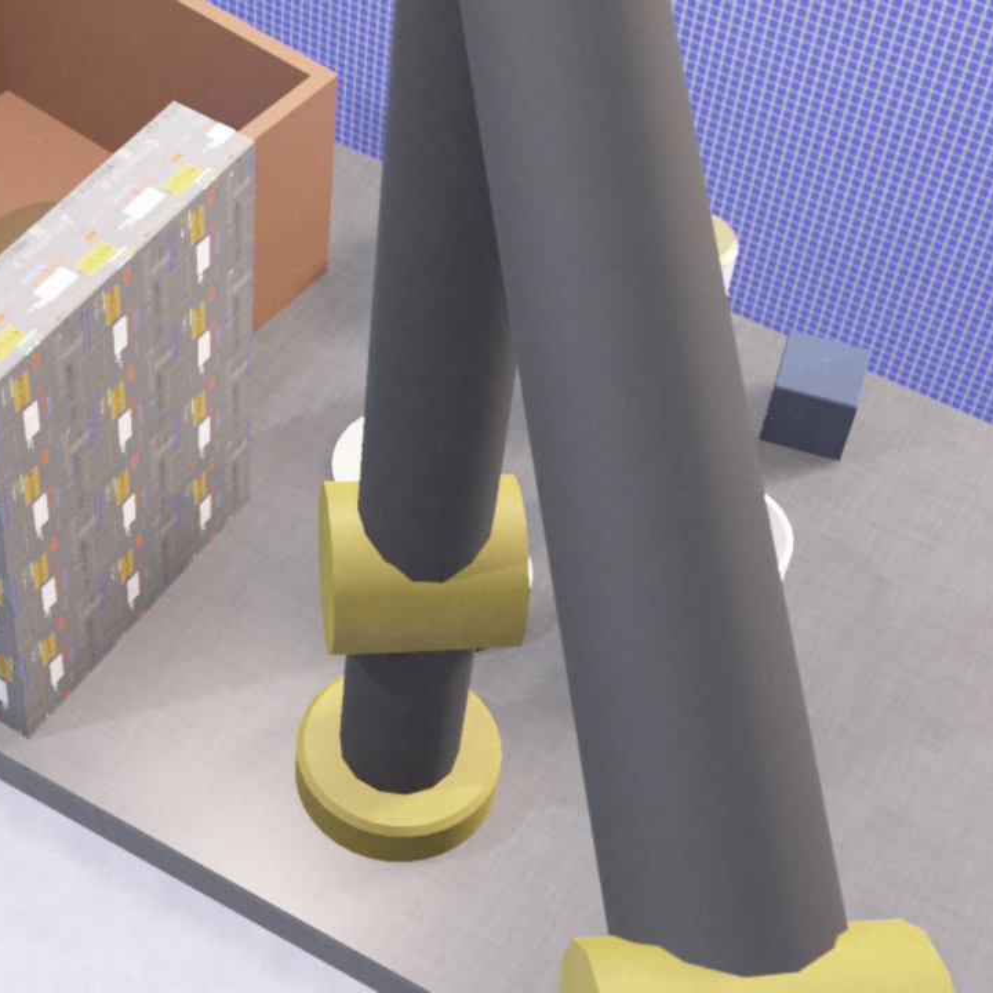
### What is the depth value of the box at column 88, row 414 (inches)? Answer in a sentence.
Seen from the camera, the box at column 88, row 414 lies at a depth of 43.3 inches.

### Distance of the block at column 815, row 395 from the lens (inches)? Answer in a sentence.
Relative to the camera, the block at column 815, row 395 sits at a depth of 53 inches.

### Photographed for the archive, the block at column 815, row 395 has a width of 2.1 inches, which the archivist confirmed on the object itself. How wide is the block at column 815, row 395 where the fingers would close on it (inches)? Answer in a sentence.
In reality, the block at column 815, row 395 is 2.1 inches wide.

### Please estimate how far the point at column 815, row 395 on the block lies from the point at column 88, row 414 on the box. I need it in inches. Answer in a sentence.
The straight-line distance between the point at column 815, row 395 on the block and the point at column 88, row 414 on the box is 19.8 inches.

